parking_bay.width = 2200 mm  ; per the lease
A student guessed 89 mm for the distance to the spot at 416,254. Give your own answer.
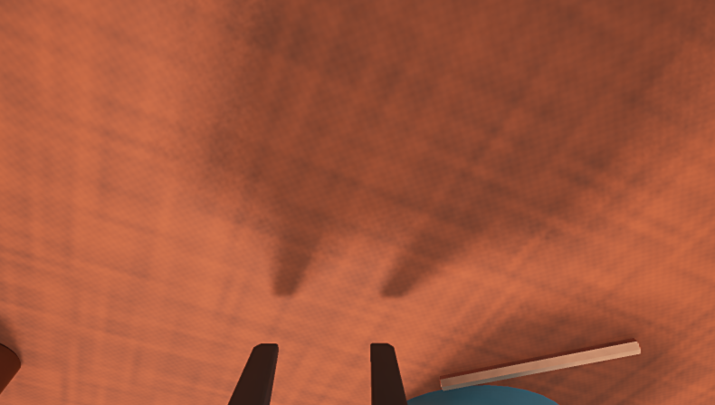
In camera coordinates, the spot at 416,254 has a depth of 107 mm.
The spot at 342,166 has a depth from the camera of 93 mm.
